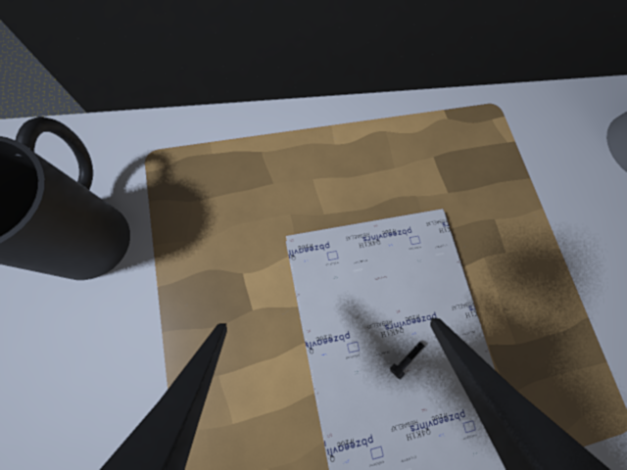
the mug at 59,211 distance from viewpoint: 19 centimeters
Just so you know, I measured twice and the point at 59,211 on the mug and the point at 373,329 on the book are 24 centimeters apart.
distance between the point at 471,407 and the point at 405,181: 21 centimeters
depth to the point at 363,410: 25 centimeters
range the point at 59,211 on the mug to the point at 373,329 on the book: 24 centimeters
